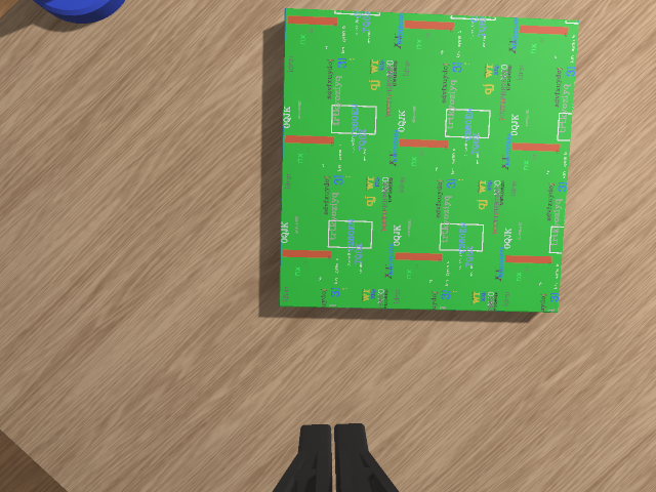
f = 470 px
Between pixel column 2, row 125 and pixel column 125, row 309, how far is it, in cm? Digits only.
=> 18.6
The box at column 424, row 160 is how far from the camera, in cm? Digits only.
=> 38.8
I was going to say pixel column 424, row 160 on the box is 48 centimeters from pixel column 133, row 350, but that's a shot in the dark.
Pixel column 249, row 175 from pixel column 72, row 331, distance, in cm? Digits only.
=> 21
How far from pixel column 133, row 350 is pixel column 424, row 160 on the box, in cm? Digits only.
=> 30.3
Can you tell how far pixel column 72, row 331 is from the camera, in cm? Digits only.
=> 41.6
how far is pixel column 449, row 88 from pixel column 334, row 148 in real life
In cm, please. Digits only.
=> 10.5
